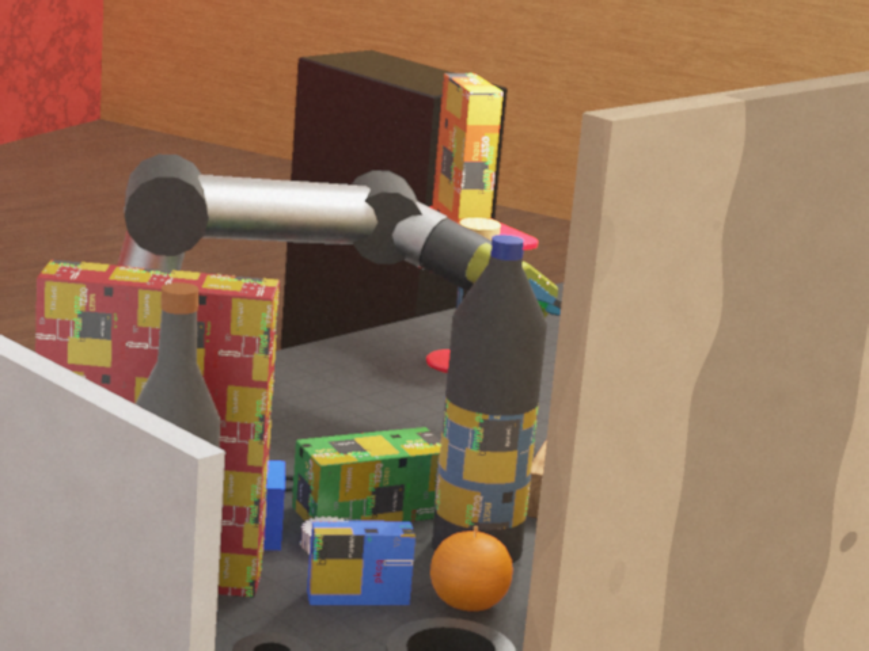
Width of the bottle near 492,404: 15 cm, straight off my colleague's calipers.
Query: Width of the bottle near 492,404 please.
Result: 15 cm wide.
